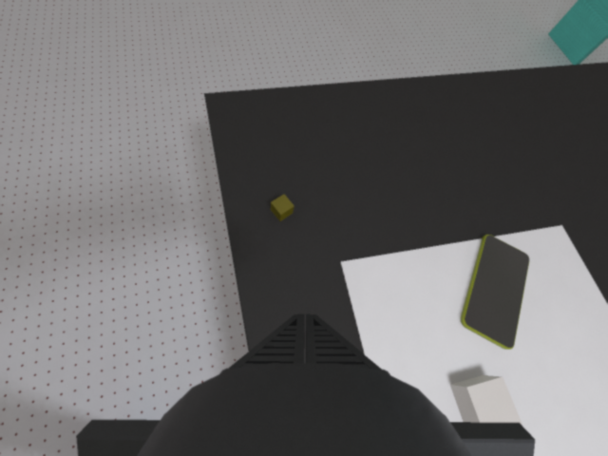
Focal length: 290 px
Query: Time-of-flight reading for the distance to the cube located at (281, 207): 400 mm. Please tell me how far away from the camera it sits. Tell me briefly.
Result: The camera is 400 mm from the cube located at (281, 207).
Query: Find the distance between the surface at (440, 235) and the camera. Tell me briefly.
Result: The depth is 443 mm.
